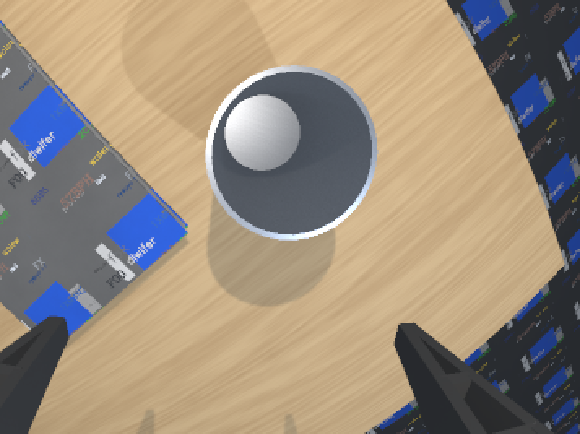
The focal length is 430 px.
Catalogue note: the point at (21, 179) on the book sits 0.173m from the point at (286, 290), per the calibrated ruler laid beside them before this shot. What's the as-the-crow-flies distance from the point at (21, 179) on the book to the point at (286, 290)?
0.173m.
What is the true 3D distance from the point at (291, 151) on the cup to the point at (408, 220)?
0.093m.
